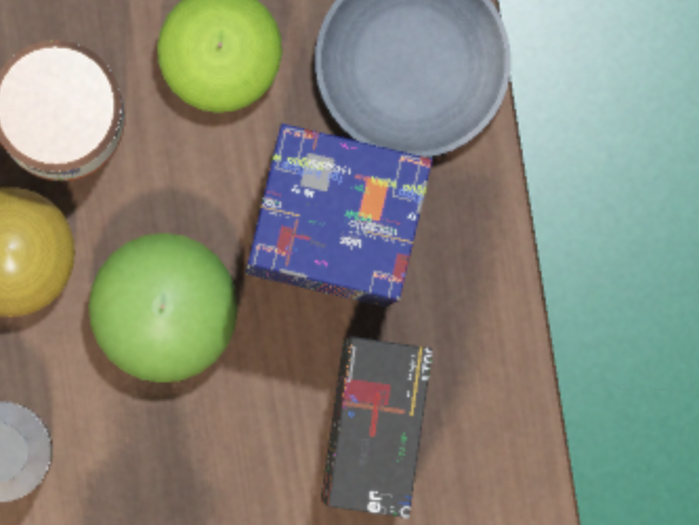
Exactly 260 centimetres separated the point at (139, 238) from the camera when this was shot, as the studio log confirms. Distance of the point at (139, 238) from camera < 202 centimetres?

nope

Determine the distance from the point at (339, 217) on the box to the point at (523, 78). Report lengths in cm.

around 92 centimetres

